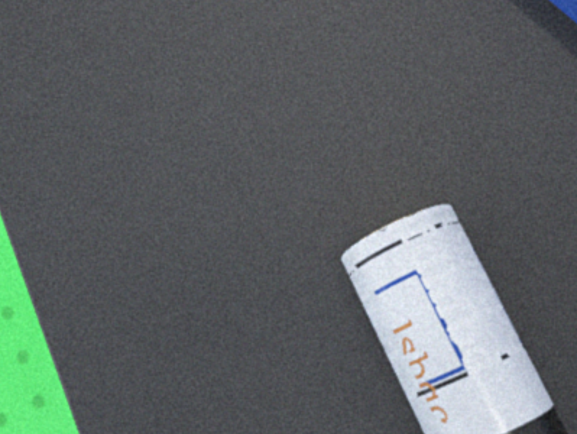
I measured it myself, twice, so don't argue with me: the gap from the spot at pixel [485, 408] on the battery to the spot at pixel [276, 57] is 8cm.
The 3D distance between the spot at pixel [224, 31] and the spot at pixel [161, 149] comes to 2.8cm.
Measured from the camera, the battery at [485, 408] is 11.9cm away.
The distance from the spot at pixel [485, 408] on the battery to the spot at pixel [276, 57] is 8cm.
